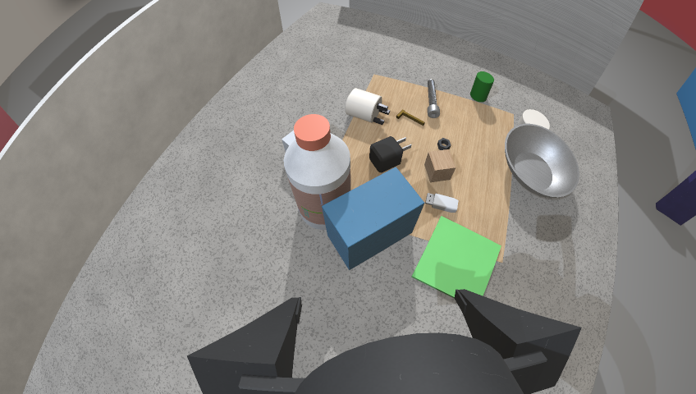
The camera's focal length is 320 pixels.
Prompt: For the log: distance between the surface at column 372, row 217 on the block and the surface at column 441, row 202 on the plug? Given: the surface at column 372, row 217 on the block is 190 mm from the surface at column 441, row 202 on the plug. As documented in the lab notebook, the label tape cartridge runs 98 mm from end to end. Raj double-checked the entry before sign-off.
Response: 190 mm

